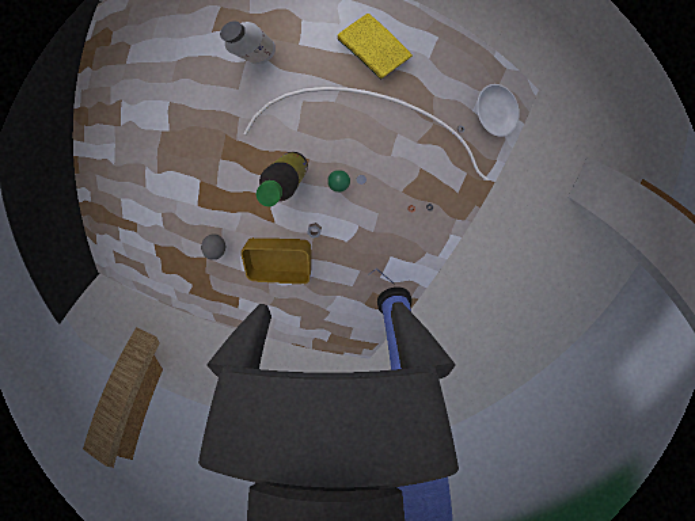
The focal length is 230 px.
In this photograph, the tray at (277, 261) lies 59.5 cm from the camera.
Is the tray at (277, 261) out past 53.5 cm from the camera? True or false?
true

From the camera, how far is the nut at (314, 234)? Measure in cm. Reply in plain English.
The depth is 54.5 cm.

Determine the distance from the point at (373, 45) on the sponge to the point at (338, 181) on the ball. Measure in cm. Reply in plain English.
I get 28.6 cm.

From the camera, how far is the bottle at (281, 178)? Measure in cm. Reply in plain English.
The camera is 31.8 cm from the bottle at (281, 178).

